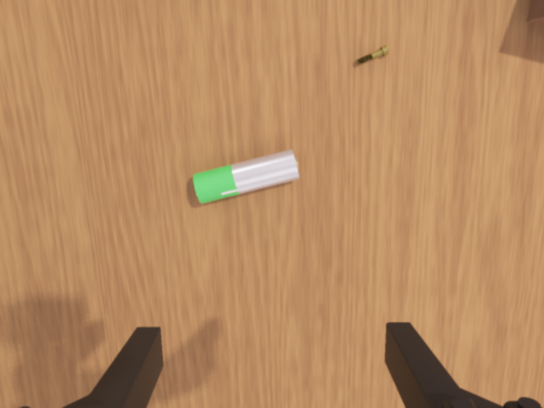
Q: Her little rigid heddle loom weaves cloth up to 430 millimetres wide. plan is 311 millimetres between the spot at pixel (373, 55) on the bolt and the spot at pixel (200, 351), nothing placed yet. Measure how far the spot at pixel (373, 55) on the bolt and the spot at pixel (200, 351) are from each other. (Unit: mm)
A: 254 millimetres
